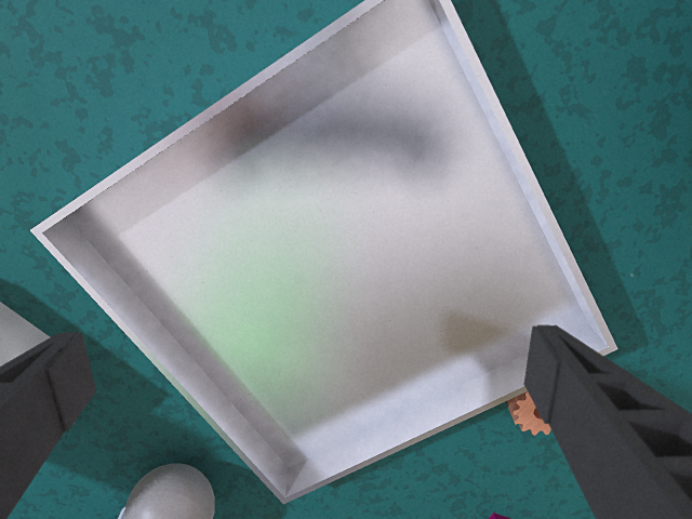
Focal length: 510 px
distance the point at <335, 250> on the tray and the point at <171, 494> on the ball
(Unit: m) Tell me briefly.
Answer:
Just about 0.14 metres.
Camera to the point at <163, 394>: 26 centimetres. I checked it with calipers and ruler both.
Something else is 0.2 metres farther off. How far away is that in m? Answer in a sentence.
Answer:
That would be 0.46 metres.
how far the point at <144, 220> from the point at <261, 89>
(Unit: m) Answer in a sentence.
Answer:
I get 0.075 metres.
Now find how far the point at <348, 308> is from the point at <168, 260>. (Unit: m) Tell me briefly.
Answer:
Straight line: 0.084 metres.
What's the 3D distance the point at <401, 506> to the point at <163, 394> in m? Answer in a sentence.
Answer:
I get 0.147 metres.
